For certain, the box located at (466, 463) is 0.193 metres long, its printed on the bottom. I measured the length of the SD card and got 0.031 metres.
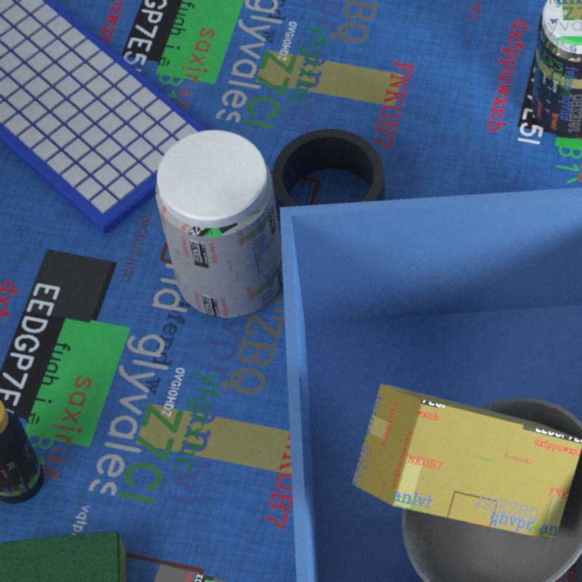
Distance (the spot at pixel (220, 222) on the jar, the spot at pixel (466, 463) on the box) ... 0.387 metres
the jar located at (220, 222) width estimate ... 0.115 metres
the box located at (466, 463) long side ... 0.193 metres
